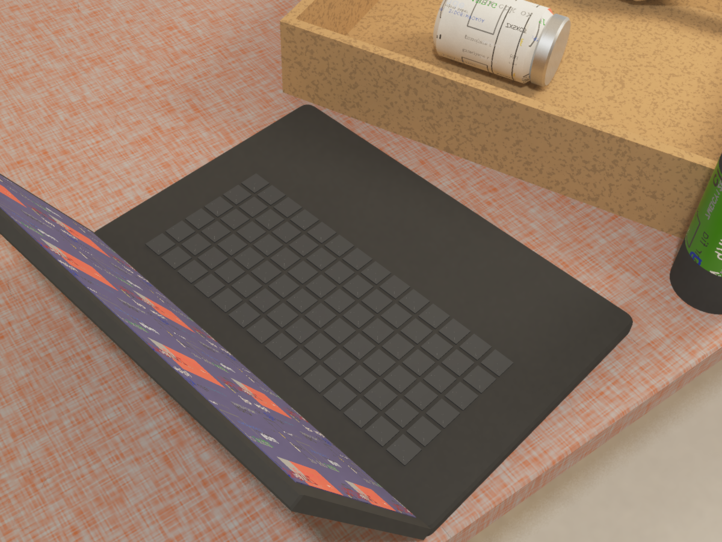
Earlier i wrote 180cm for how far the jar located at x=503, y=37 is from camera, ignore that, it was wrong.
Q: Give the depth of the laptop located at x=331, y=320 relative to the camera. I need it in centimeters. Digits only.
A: 64.6
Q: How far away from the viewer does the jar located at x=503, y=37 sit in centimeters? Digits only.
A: 80.2
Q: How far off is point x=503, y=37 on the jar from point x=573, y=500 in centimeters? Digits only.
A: 72.7
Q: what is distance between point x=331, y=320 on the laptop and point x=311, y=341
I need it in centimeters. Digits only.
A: 2.4
